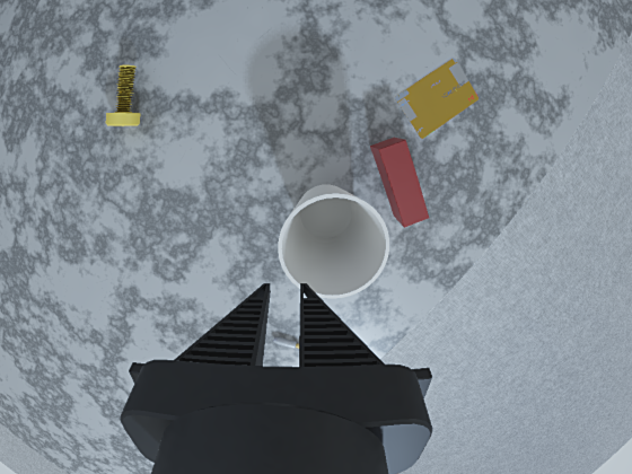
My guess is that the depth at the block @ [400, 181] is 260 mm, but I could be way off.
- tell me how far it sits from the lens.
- Its depth is about 315 mm.
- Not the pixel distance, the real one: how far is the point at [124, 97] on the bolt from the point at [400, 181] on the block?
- Around 290 mm, point to point.
